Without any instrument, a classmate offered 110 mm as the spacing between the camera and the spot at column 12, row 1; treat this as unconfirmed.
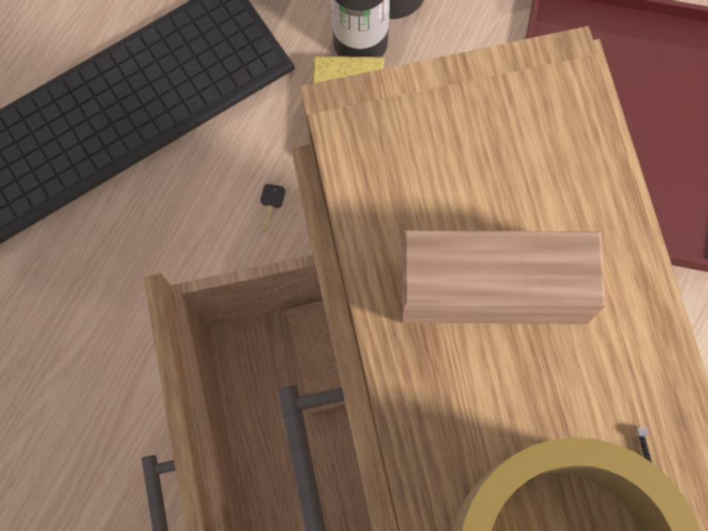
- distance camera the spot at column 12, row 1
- 1092 mm
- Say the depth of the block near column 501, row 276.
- 431 mm
